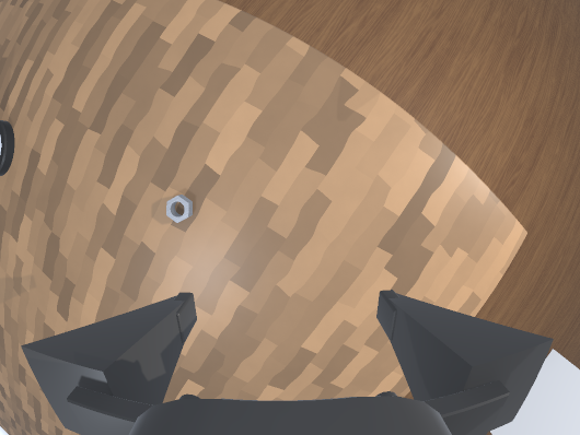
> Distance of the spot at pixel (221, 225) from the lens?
Approximately 29.9 centimeters.
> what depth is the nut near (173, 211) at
Approximately 28.8 centimeters.
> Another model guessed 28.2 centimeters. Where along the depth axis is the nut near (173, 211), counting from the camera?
Approximately 28.8 centimeters.
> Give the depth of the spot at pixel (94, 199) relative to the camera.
Approximately 29.1 centimeters.
